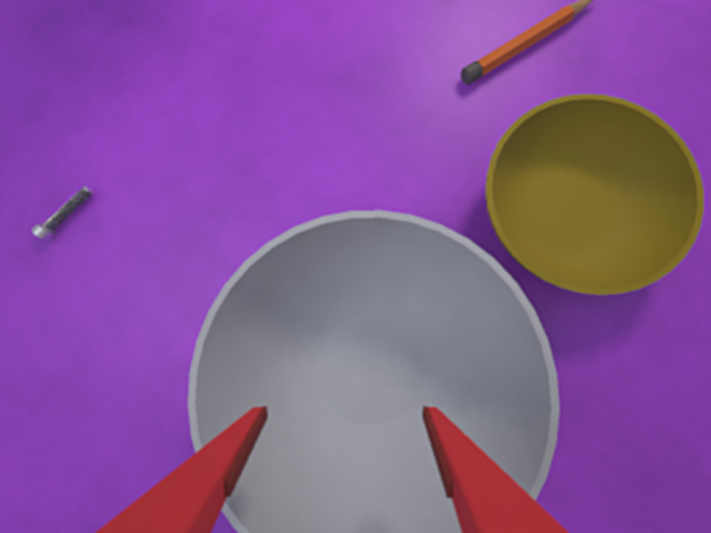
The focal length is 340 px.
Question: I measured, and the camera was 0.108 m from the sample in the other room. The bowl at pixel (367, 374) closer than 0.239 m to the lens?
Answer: Yep.

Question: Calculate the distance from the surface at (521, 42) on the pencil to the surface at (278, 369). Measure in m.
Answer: 0.229 m.

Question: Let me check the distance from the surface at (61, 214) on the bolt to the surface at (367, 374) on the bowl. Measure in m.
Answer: 0.202 m.

